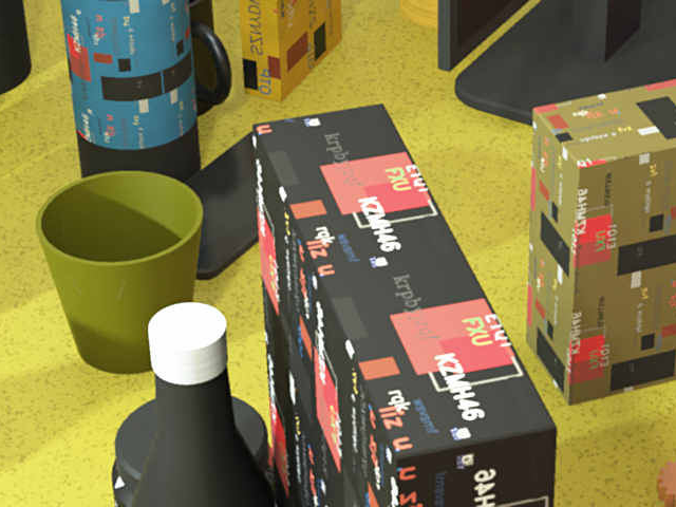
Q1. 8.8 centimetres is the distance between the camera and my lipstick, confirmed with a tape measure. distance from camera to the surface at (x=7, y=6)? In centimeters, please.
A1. 138.8

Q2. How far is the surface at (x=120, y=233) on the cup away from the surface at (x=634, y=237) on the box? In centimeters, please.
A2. 29.8

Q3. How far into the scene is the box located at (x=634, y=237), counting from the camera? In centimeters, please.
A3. 107.9

